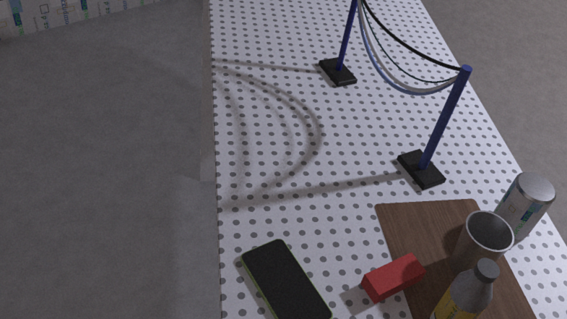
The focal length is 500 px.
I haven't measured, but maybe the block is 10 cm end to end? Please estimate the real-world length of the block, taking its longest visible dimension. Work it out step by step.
Distance: about 77.5 cm
Endpoints: (365, 291), (420, 263)
Apparent size = sqrt((420 - 365)^2 + (291 - 263)^2) = 62 px
Physical size = distance * apparent size / focal length = 77.5 * 62 / 500 = 9.6 cm
